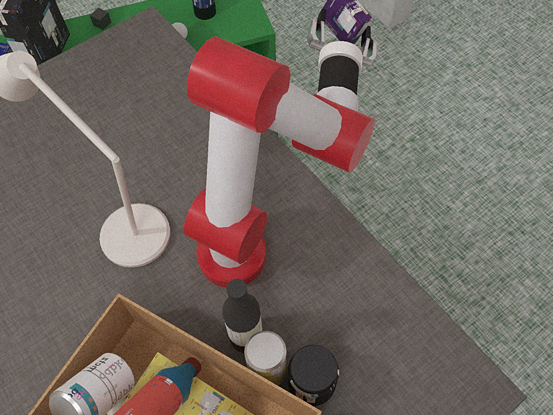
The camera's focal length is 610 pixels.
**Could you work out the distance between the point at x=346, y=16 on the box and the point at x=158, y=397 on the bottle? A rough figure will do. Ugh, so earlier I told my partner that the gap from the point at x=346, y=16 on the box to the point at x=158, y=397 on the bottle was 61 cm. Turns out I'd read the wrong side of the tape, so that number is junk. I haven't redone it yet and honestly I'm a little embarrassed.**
74 cm

